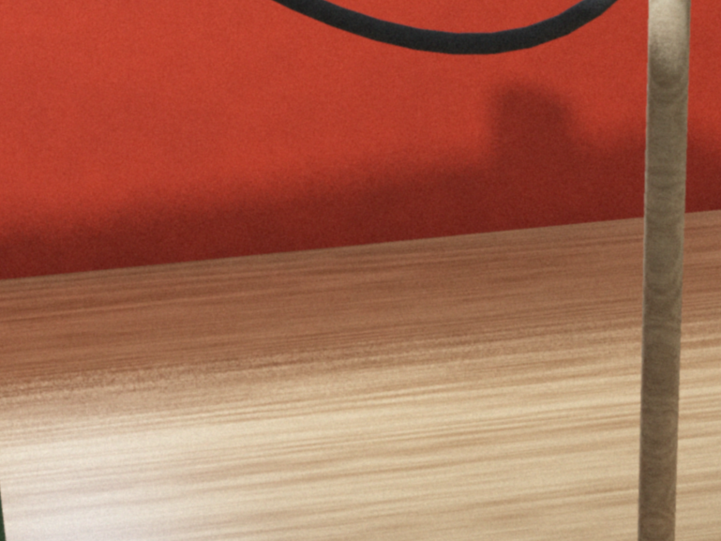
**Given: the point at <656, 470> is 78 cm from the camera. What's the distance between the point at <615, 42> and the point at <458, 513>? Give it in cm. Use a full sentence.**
The direct distance between the point at <615, 42> and the point at <458, 513> works out to 54.9 cm.

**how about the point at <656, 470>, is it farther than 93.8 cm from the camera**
no

